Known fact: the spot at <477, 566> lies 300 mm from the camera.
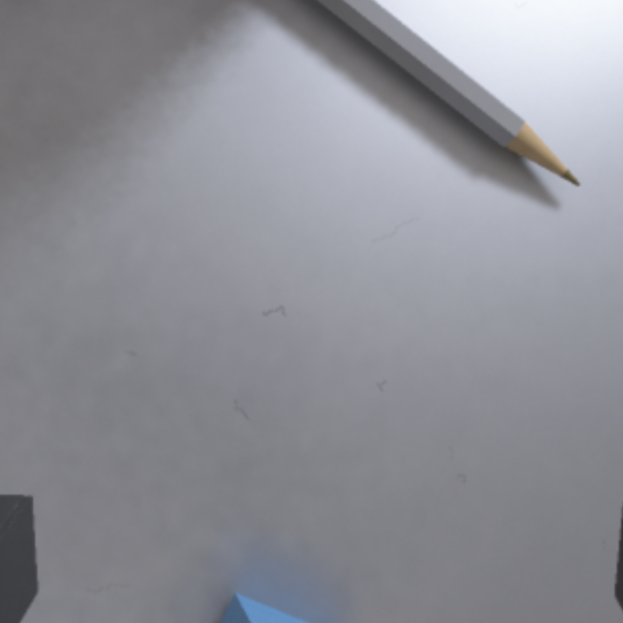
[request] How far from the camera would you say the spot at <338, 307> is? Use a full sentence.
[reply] The camera is separated from the spot at <338, 307> by 294 mm.
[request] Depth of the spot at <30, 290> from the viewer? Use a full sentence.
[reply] The range from the camera to the spot at <30, 290> is 275 mm.
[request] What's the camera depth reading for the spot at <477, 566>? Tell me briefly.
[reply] The scene depth at the spot at <477, 566> is 300 mm.
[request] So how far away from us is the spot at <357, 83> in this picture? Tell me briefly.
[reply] The depth of the spot at <357, 83> is 298 mm.
